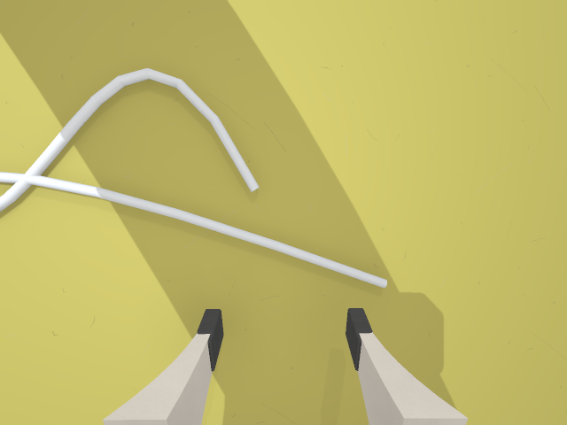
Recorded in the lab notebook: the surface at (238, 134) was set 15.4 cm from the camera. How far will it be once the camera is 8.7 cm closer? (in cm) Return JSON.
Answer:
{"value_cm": 6.7}
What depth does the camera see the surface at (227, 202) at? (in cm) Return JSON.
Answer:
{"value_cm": 15.3}
